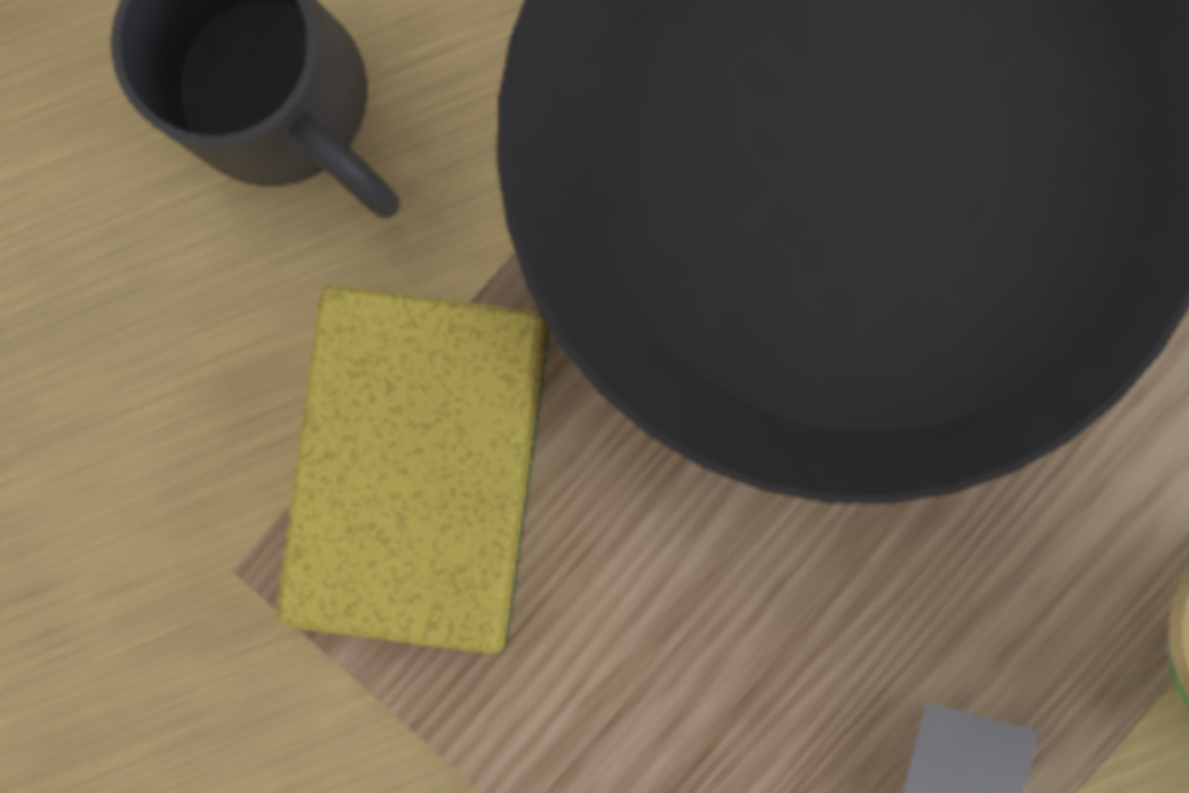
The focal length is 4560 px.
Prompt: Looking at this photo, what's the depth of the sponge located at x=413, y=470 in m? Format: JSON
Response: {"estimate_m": 1.5}

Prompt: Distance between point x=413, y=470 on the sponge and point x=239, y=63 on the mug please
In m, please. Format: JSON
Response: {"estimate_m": 0.15}

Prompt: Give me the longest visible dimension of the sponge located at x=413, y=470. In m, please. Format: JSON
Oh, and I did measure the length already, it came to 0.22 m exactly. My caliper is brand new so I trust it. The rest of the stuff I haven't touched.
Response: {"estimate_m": 0.22}

